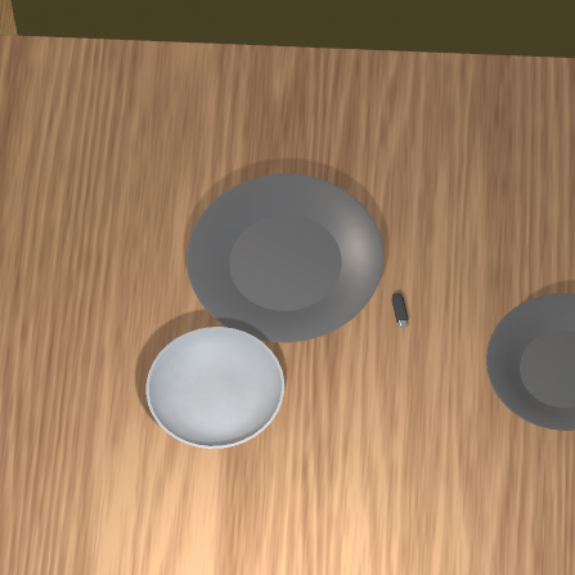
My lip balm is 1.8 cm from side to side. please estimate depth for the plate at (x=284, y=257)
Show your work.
Physical span ≈ 21.2 cm
Opposite edges: (187, 257), (382, 257)
Span in pixels = 382 - 187 = 195 px
Focal length ≈ 2870 px
Depth = focal length · physical span / span in pixels = 2870 · 21.2 / 195 = 312.0 cm
